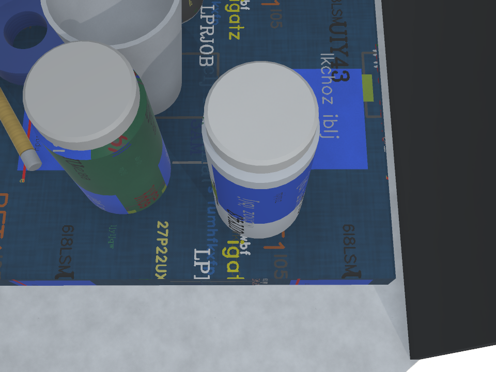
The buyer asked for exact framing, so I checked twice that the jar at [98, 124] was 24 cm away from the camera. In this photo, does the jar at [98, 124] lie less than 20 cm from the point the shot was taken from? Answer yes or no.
no
